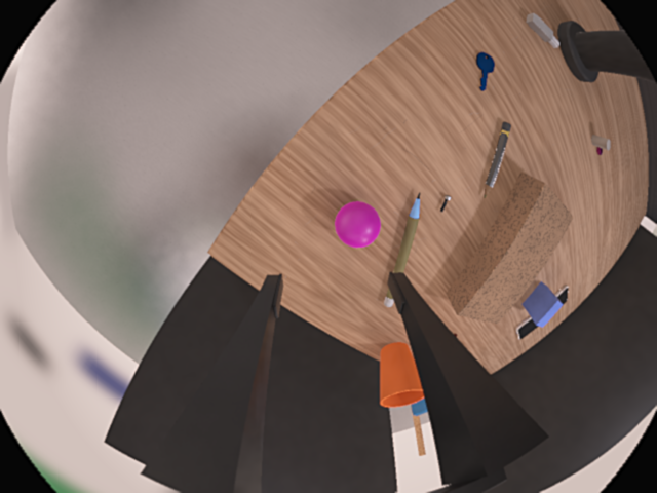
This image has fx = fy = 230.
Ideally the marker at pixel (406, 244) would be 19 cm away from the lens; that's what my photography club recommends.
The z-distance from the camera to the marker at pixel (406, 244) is 23.1 cm.
